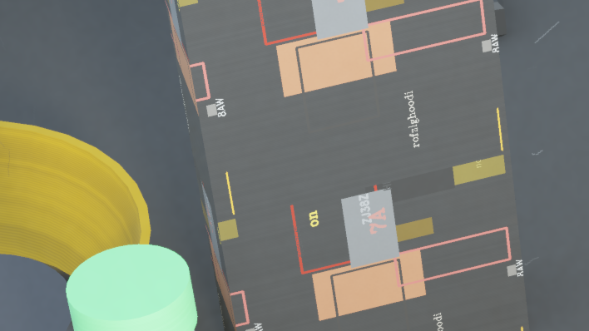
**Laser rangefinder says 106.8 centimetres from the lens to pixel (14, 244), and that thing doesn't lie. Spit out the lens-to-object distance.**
106.8 centimetres

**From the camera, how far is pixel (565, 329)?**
101.8 centimetres

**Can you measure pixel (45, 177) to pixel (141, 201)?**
5.4 centimetres

